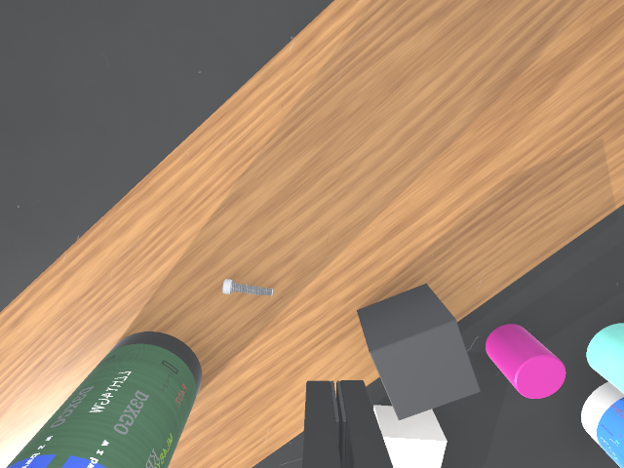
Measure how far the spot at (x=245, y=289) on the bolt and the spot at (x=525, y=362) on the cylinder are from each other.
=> about 17.5 centimeters
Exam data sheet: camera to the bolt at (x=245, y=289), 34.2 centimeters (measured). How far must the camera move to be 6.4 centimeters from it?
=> 27.8 centimeters
